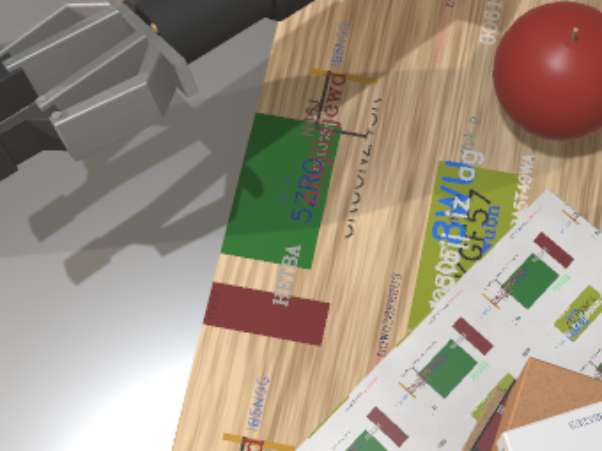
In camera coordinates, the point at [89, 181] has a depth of 26 inches.
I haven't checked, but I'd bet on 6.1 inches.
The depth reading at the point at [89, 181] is 26 inches.
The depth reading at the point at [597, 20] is 23.6 inches.
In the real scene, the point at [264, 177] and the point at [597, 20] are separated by 8.2 inches, point to point.
